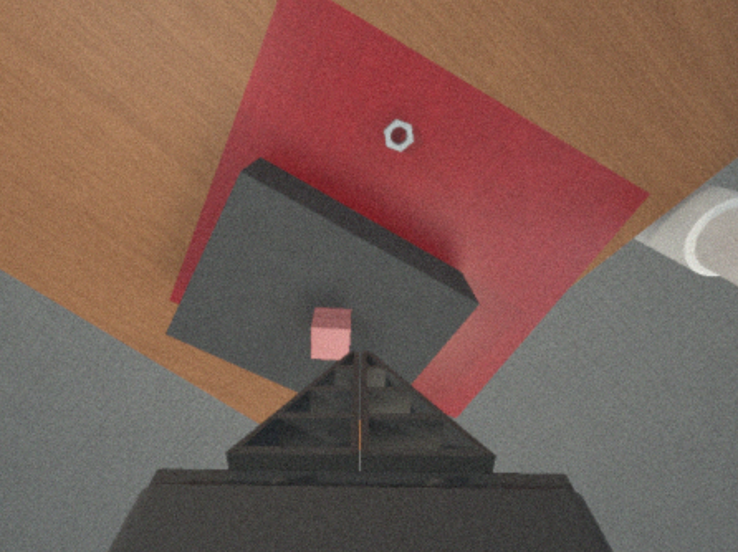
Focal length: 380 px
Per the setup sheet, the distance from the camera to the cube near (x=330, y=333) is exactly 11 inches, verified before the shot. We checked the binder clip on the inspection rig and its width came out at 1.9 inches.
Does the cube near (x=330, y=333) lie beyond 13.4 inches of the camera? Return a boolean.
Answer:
False
